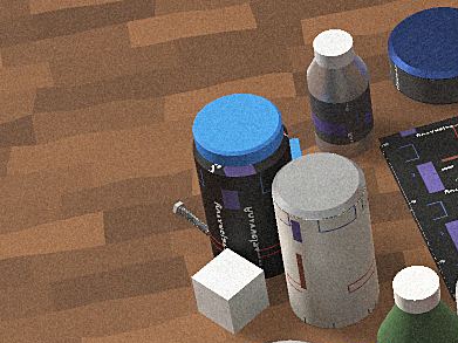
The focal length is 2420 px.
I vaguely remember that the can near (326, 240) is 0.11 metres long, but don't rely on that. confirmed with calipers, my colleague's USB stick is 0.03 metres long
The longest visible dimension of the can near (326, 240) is 0.13 metres.
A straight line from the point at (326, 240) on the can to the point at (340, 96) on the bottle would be 0.18 metres long.
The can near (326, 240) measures 0.06 metres across.
